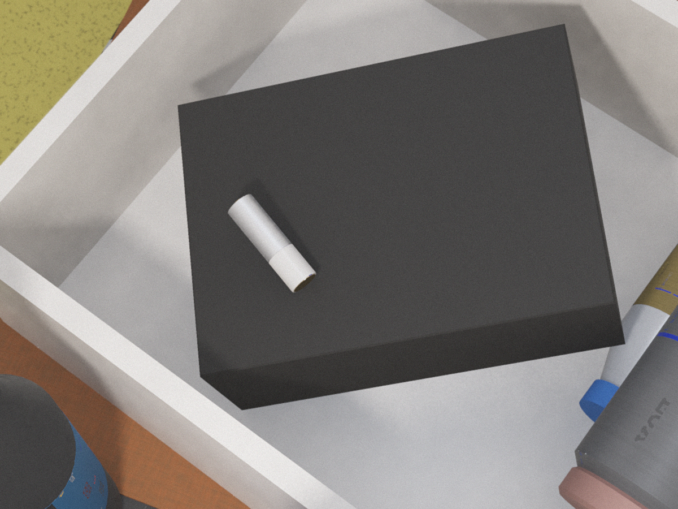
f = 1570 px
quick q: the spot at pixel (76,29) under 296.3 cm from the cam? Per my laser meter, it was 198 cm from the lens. Yes.
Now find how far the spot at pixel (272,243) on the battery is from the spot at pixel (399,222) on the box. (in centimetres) 6.5 cm.
